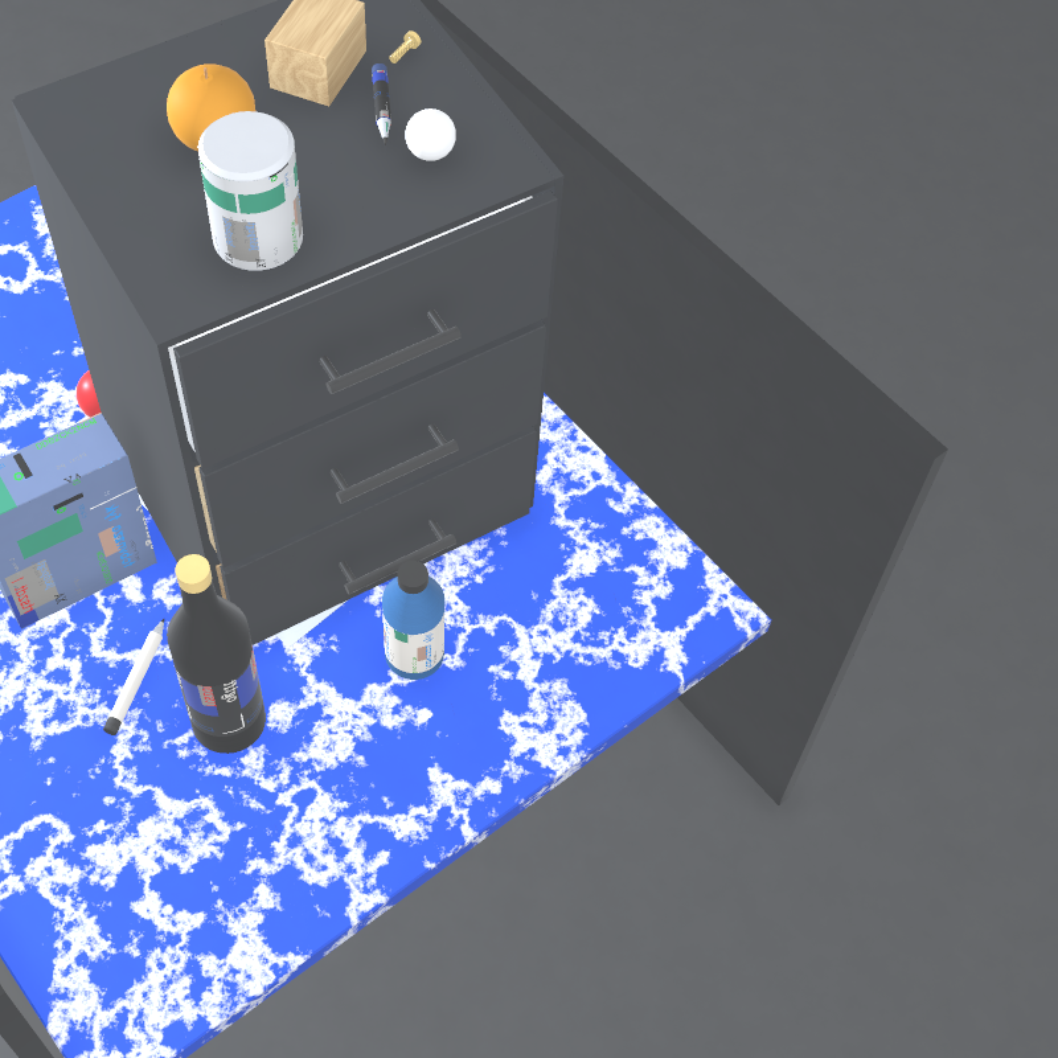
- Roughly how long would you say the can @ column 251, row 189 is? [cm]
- Approx. 12 cm.
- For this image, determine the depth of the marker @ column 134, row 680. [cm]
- Approx. 170 cm.
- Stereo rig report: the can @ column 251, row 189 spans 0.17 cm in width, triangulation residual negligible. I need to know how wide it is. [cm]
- Roughly 7 cm. The 0.17 cm figure must have the wrong number or unit.
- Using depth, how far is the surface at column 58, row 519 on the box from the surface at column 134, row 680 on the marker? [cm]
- Approx. 19 cm.
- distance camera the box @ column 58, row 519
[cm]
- Approx. 164 cm.
